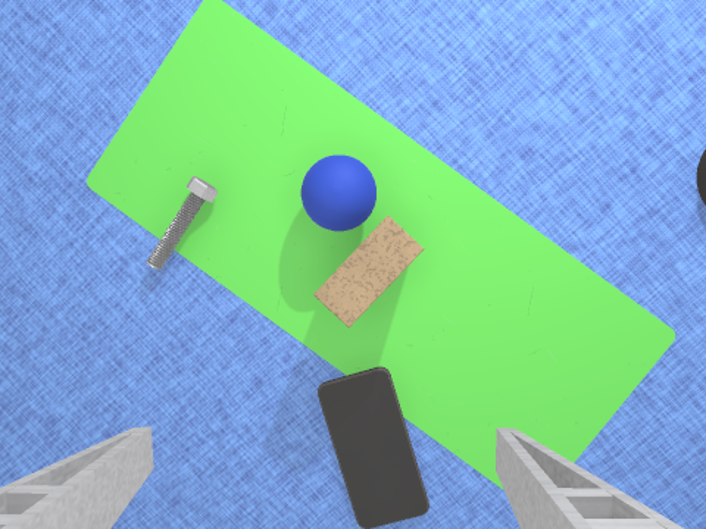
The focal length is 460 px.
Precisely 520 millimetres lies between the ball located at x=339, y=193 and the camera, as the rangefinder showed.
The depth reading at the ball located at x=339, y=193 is 520 millimetres.
